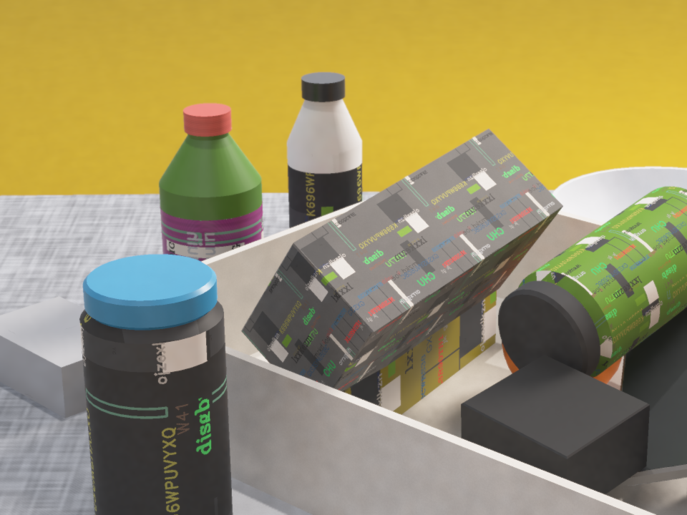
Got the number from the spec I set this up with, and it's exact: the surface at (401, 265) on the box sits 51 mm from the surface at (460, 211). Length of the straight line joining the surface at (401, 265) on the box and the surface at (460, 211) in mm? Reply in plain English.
The straight-line distance between the surface at (401, 265) on the box and the surface at (460, 211) is 51 mm.
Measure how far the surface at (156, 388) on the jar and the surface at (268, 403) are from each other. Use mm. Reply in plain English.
In the real scene, the surface at (156, 388) on the jar and the surface at (268, 403) are separated by 88 mm, point to point.
